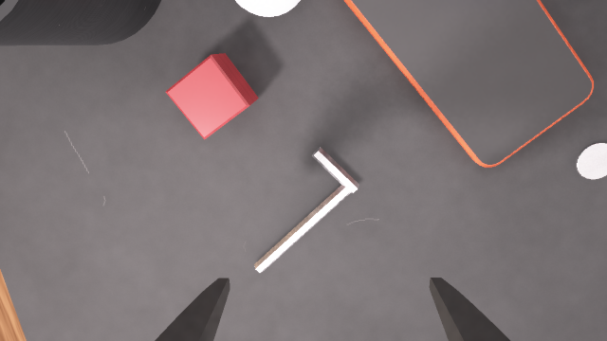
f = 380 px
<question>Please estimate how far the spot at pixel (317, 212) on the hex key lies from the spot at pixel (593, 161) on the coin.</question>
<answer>I'd say 0.159 m.</answer>
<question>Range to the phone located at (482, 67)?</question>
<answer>Around 0.196 m.</answer>
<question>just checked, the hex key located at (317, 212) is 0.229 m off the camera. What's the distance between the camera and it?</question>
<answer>It's 0.229 m, as stated.</answer>
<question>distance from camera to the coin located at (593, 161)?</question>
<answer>That's 0.215 m.</answer>
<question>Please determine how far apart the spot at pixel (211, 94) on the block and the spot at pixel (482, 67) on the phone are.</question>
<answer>It comes to 0.139 m.</answer>
